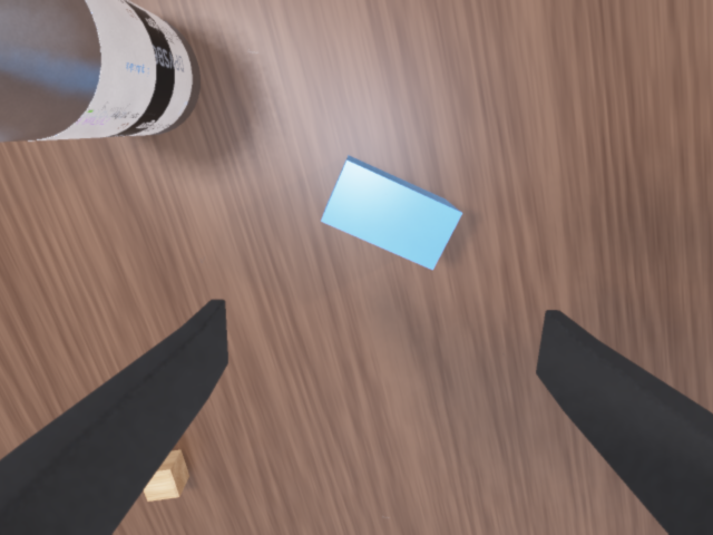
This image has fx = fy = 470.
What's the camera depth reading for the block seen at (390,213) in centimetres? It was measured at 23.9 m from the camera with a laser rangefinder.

It looks closer to 23.9 cm, so I'd double-check that 23.9 m.

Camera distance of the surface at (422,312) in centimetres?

30.5 cm.

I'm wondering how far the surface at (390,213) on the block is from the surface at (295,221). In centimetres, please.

7.3 cm.

